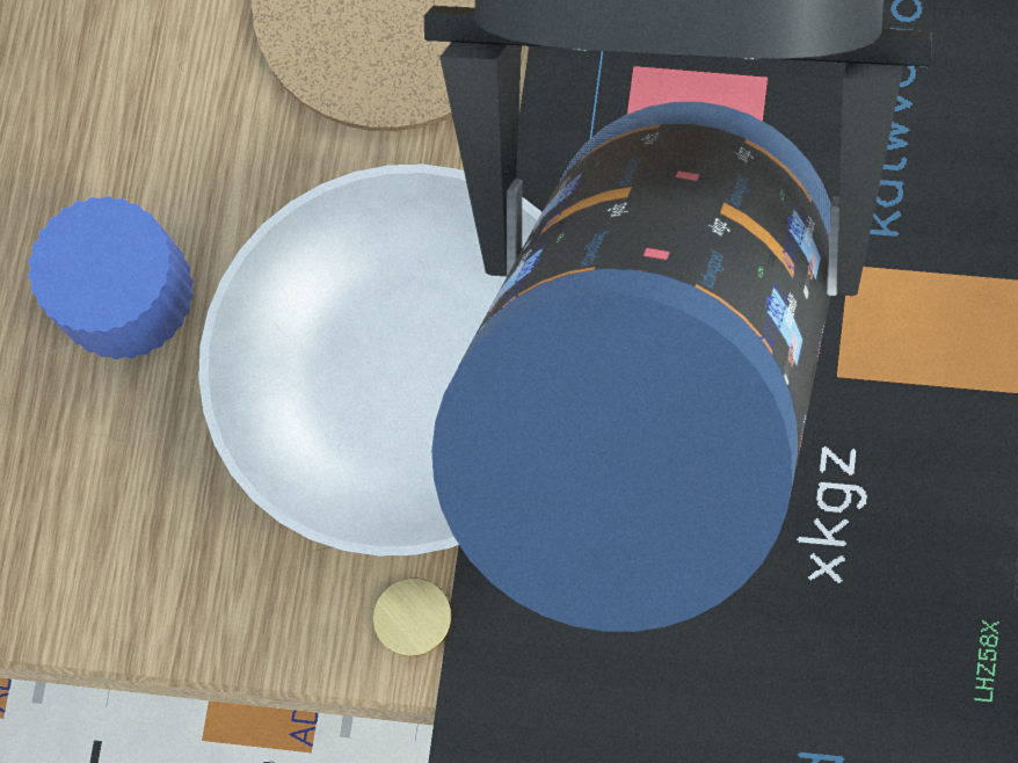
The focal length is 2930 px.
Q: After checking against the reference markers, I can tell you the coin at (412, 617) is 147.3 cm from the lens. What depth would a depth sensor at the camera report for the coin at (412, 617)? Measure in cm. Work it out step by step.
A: Depth ≈ 147.3 cm (as stated)
No estimate is needed, so the answer is 147.3 cm.
